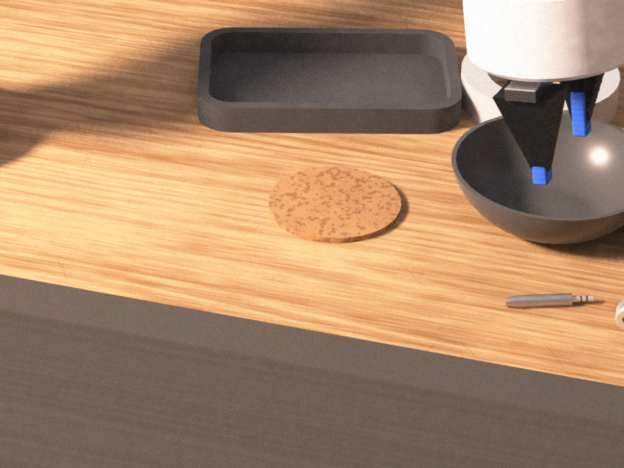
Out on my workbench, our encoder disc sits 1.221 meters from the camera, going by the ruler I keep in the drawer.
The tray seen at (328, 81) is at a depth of 1.383 meters.
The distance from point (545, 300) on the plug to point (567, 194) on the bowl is 0.124 meters.
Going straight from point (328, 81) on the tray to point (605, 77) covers 0.196 meters.
